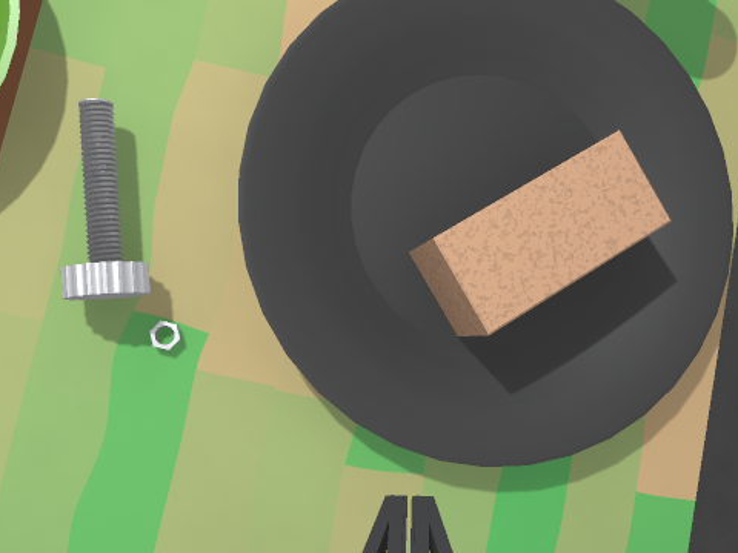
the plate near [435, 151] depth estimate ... 30.7 centimetres
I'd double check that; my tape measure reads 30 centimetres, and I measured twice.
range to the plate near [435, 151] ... 30 centimetres
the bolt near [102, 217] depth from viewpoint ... 26.5 centimetres
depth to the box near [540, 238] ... 25.9 centimetres
